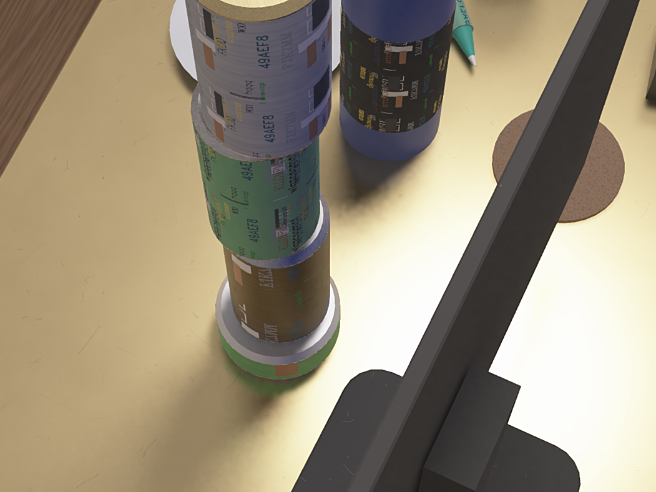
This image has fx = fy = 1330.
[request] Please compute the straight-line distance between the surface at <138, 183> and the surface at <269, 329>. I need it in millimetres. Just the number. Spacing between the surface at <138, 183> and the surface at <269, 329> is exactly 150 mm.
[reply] 150
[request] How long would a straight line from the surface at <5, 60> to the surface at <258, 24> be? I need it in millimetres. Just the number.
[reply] 1149
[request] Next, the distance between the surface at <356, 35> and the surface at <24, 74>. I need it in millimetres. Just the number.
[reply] 909
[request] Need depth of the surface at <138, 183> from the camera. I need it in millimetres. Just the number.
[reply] 791
